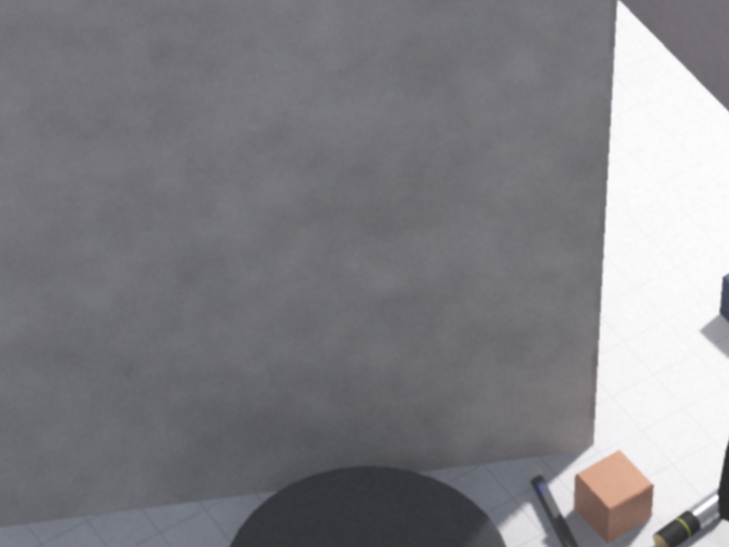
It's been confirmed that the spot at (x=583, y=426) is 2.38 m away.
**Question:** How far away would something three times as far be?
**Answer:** 7.14 m

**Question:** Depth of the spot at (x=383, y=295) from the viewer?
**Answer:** About 2.26 m

